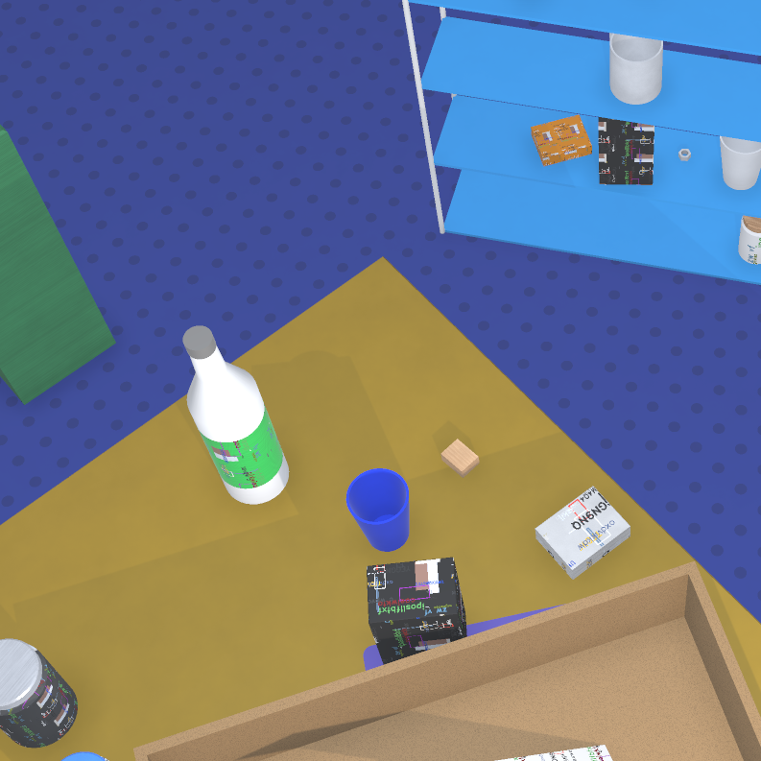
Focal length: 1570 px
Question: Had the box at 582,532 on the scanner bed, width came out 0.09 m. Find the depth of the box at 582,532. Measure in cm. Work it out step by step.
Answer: Physical size = 9.0 cm (from the question)
Endpoints: (551, 555), (613, 508)
Apparent size = sqrt((613 - 551)^2 + (555 - 508)^2) = 78 px
Depth = focal length * physical size / apparent size = 1570 * 9.0 / 78 = 181.2 cm
